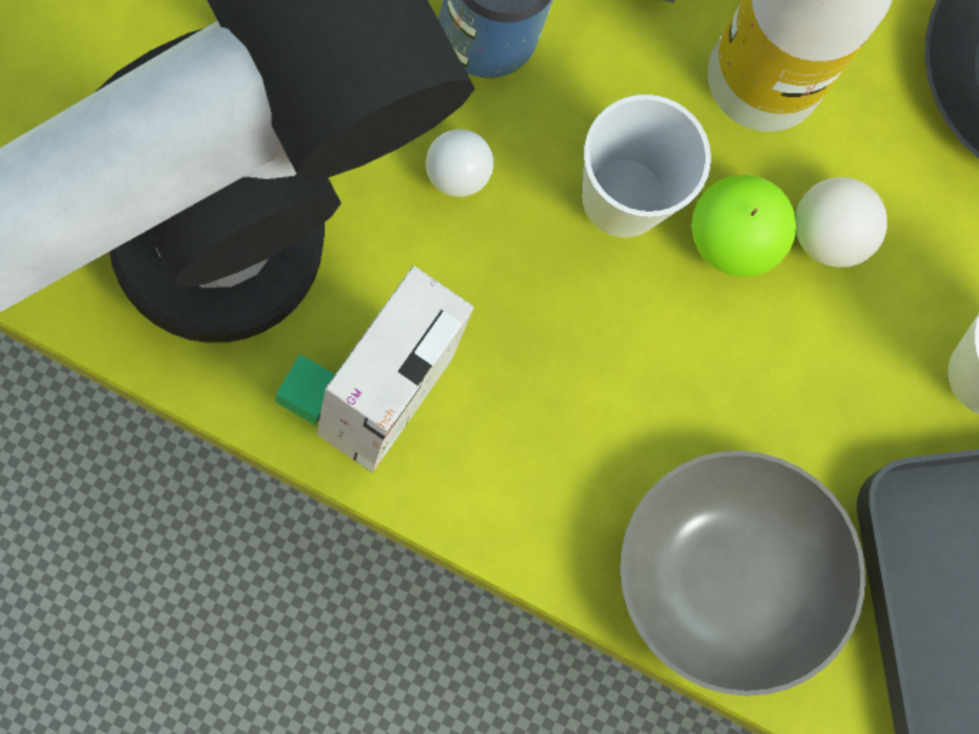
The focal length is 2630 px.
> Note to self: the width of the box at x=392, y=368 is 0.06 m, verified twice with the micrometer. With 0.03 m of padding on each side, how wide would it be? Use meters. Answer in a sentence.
Going by the figure you gave, it's 0.12 m.
